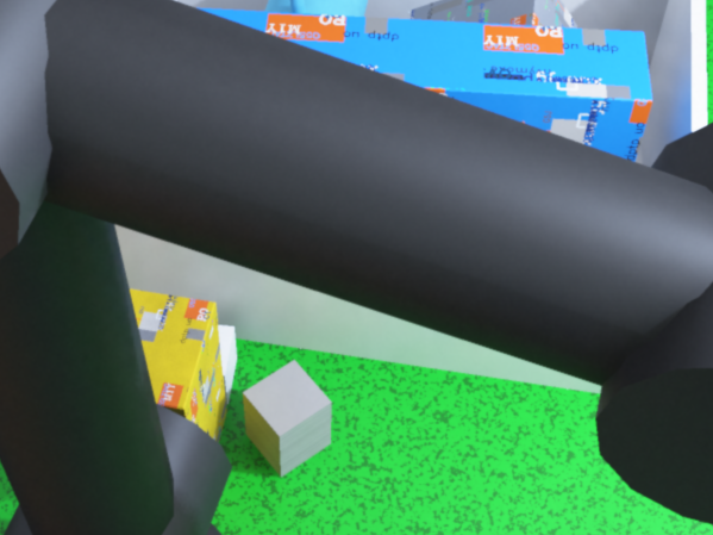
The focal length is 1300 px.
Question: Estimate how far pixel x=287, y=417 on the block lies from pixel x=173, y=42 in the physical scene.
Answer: 440 millimeters

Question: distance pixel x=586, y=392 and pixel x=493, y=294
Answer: 492 millimeters

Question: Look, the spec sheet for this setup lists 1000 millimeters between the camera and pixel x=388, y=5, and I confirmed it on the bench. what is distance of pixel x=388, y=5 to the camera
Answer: 1000 millimeters

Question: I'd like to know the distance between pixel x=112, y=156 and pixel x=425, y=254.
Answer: 97 millimeters

